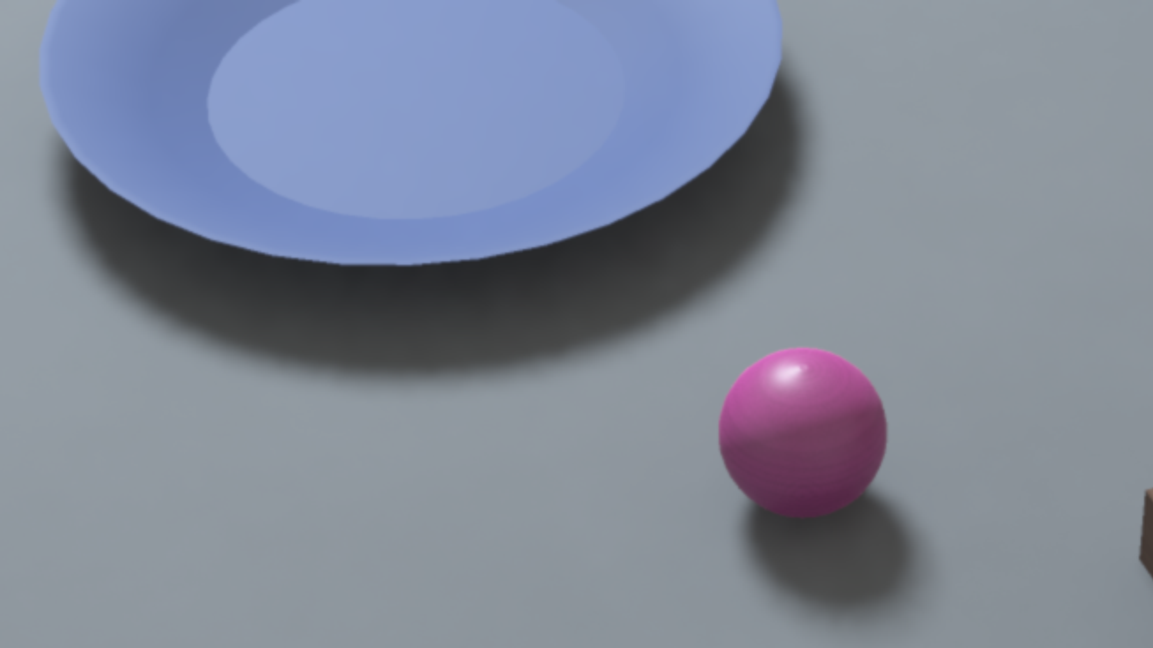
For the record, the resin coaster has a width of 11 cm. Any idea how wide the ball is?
4 cm or so.
